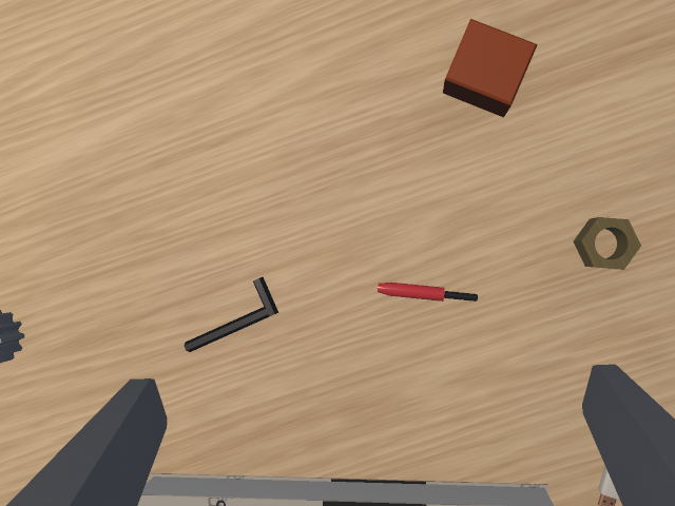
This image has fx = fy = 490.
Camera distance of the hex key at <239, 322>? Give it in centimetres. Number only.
27.5
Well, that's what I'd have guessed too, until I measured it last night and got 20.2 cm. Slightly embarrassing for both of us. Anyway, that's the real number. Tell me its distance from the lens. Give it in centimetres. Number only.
20.2
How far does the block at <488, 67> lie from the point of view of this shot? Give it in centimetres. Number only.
17.2
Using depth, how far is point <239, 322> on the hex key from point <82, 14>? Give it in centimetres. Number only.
14.7
